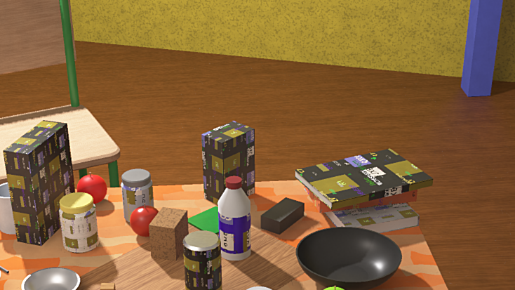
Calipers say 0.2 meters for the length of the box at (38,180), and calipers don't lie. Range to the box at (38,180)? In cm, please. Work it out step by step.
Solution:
Physical size ≈ 20.0 cm (given)
Endpoints: (33, 127), (47, 240)
Size in pixels = √((47 - 33)² + (240 - 127)²) = 114 px
Focal length ≈ 890 px
Distance from the camera = focal length · physical size / size in pixels = 890 · 20.0 / 114 = 156.1 cm
